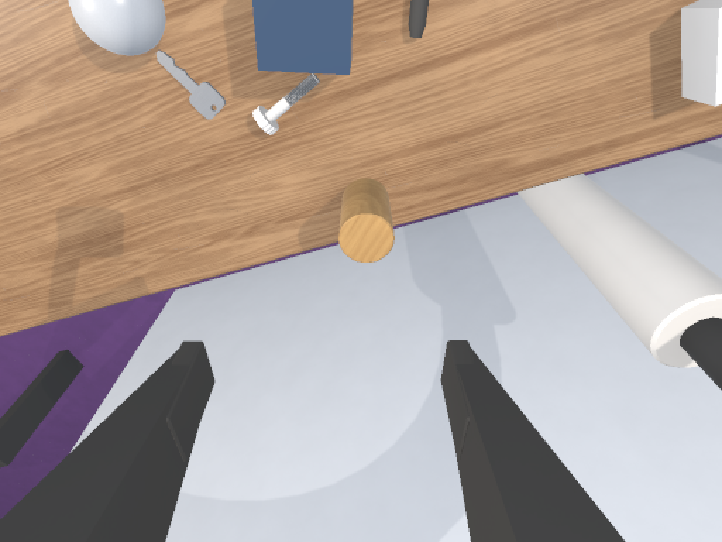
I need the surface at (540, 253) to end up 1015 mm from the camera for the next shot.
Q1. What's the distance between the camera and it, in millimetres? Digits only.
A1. 818

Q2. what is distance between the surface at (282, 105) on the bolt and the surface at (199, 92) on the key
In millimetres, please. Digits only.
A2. 58

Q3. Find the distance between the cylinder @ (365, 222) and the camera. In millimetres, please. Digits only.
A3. 261

